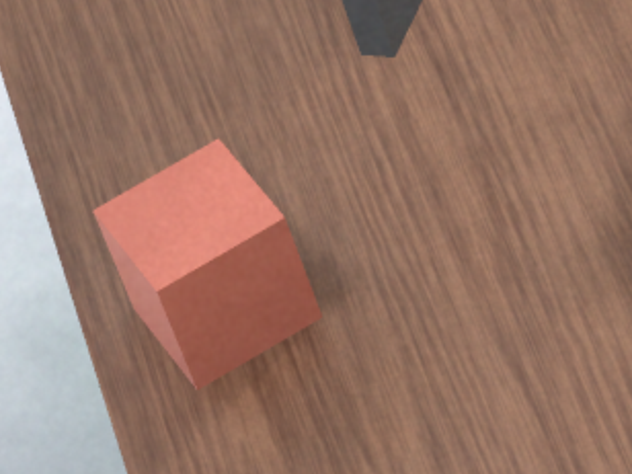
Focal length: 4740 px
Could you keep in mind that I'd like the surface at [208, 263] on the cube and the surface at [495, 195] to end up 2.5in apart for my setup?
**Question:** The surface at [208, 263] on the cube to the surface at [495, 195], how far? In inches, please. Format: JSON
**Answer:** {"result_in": 3.2}

